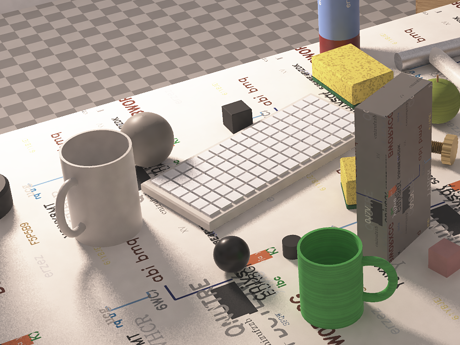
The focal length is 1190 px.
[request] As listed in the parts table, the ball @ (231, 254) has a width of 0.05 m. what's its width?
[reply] 0.05 m
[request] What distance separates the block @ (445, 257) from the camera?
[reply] approx. 1.61 m
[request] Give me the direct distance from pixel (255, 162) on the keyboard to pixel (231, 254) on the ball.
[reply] approx. 0.26 m
